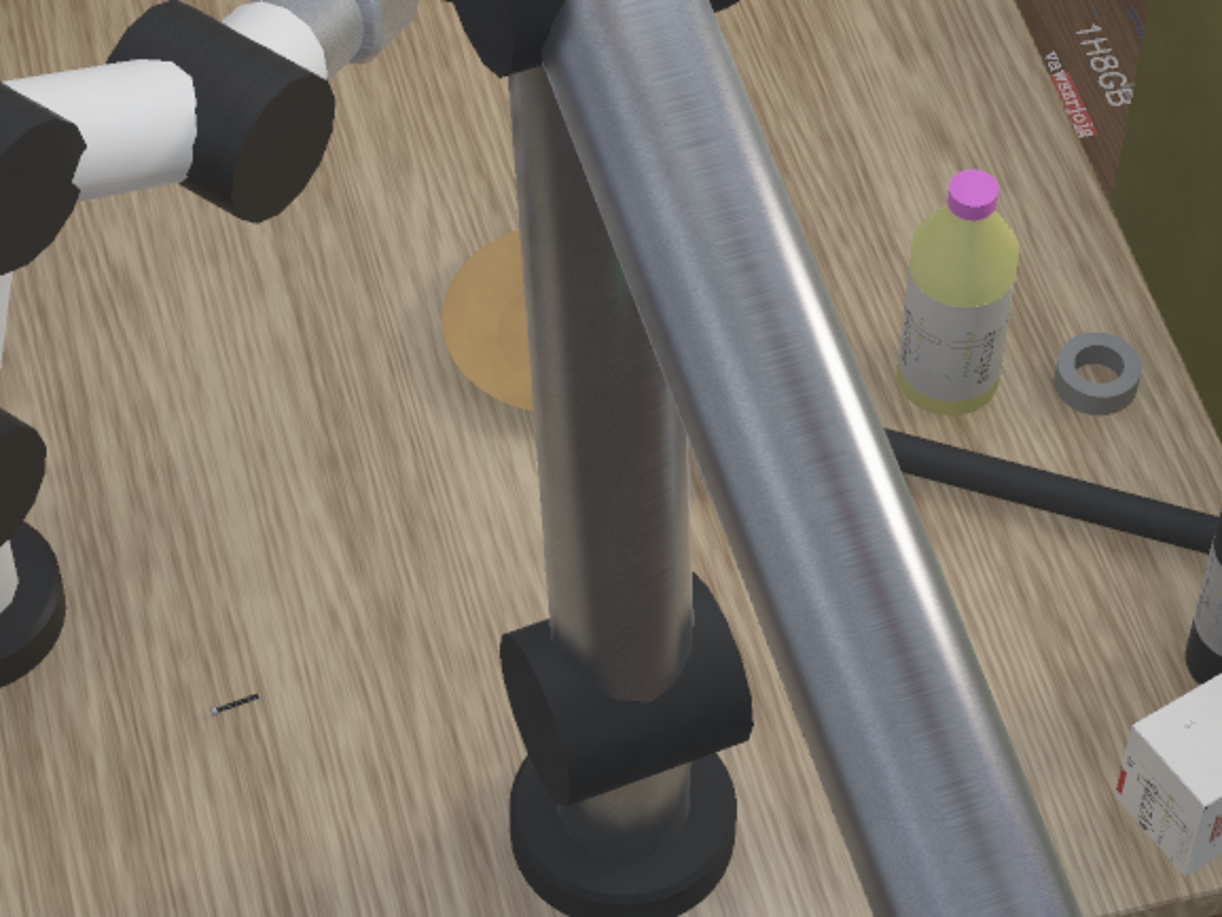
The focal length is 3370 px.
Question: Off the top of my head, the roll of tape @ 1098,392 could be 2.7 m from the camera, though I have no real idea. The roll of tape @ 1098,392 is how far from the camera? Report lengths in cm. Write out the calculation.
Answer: Actual size ~ 5.4 cm
Endpoints: (1055, 373), (1140, 373)
Size in pixels = 1140 - 1055 = 85 px
Depth = focal length * actual size / size in pixels = 3370 * 5.4 / 85 = 214.1 cm
